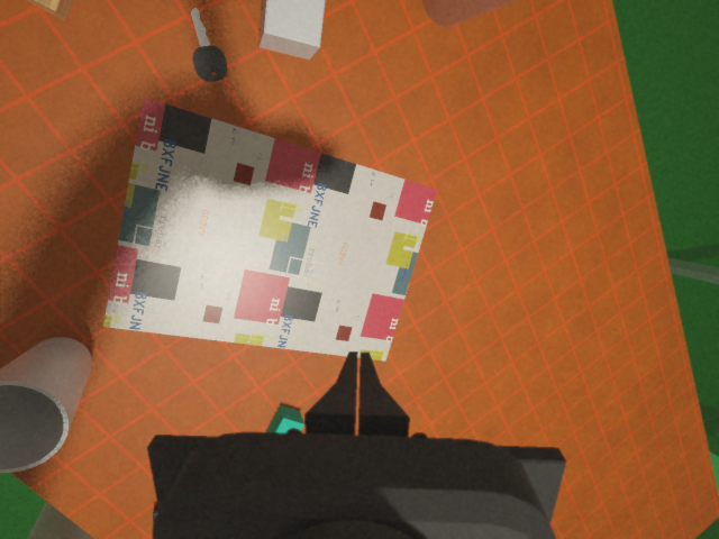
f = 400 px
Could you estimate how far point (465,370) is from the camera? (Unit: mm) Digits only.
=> 526
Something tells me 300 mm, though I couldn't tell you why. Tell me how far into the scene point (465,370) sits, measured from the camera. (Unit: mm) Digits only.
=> 526
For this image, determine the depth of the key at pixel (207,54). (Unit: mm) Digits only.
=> 345
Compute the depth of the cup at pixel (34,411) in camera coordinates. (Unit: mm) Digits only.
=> 336
